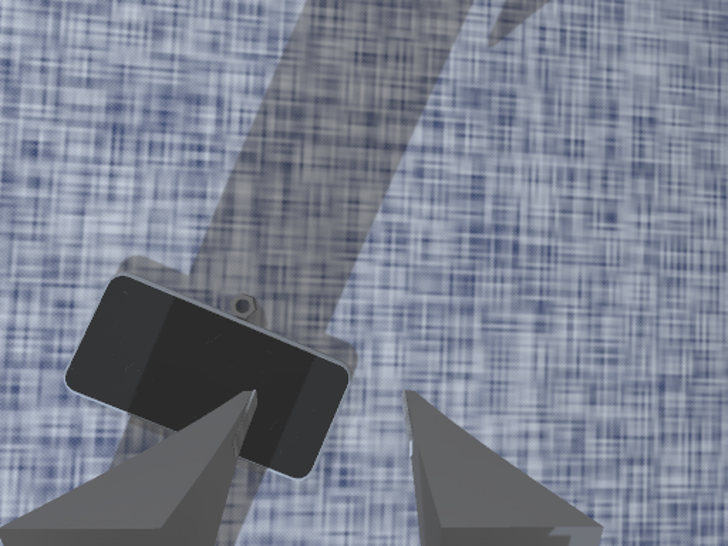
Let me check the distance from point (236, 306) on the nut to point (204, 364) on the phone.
1.5 inches
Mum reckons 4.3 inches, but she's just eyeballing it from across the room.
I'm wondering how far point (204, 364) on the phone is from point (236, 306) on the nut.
1.5 inches
